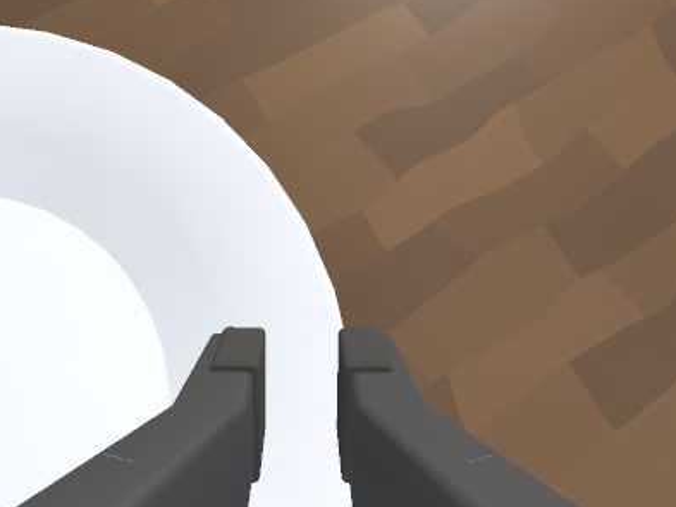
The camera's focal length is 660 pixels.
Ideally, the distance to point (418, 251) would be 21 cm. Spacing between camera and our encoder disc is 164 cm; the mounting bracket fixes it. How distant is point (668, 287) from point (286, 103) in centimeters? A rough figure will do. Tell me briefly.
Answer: They're about 15 cm apart.
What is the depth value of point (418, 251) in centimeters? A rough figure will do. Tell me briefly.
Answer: Depth: 22 cm.
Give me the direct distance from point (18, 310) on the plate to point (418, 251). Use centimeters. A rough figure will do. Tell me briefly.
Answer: It comes to 13 cm.
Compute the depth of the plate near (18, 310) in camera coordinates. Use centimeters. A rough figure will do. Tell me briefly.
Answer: Approximately 20 cm.
